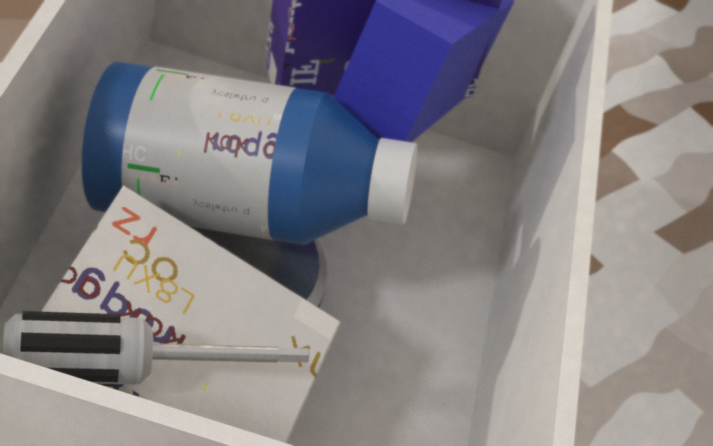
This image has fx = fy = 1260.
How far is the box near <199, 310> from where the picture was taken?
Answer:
422 mm
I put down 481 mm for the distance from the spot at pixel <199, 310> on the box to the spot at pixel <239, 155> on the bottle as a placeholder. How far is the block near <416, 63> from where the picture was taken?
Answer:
462 mm
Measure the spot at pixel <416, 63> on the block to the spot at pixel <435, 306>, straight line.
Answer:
123 mm
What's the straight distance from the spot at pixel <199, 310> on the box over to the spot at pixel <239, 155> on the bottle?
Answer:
58 mm
